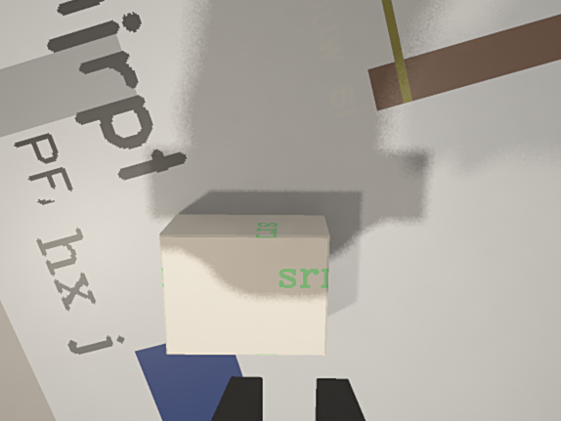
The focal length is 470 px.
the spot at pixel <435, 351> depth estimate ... 20.9 cm
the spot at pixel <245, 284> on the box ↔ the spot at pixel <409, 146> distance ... 8.4 cm
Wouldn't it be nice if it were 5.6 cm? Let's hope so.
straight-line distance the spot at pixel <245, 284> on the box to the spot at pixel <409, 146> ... 8.4 cm
